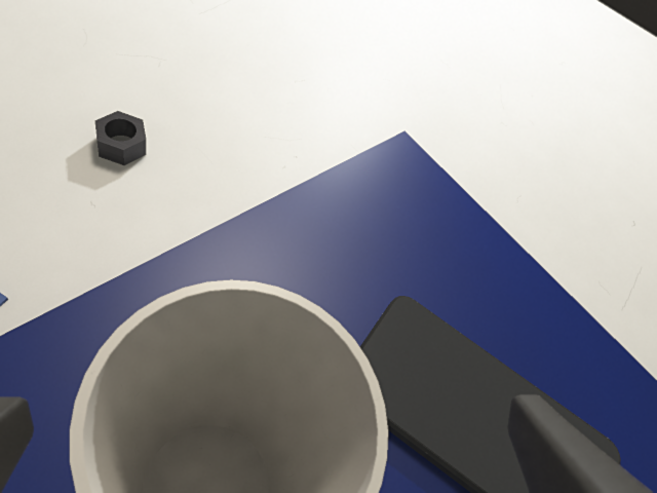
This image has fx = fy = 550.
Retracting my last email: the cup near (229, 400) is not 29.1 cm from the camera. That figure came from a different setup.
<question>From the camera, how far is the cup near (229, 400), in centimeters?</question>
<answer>22.3 cm</answer>
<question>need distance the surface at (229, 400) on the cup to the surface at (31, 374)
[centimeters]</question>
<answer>9 cm</answer>
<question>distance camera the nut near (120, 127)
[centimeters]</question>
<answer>31.8 cm</answer>
